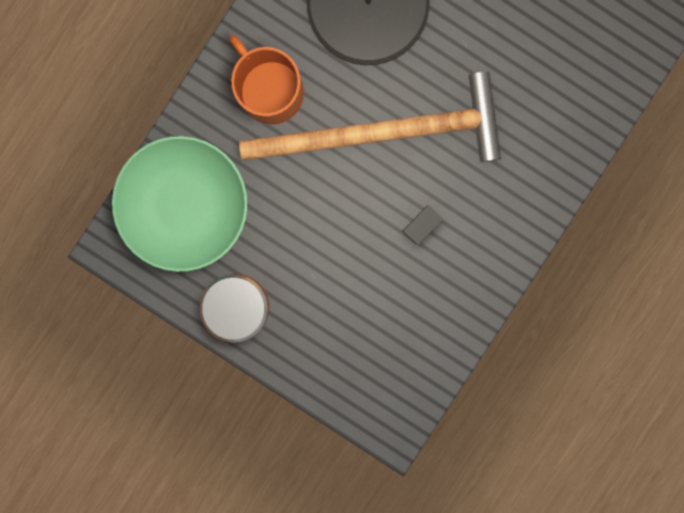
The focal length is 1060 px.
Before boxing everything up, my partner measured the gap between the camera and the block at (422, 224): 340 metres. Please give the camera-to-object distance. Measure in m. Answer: It looks closer to 1.31 metres, so I'd double-check that 340 metres.
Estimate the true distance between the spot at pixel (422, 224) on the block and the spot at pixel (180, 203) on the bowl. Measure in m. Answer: 0.31 metres.
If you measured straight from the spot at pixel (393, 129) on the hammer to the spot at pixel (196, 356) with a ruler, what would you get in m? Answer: 1.05 metres.
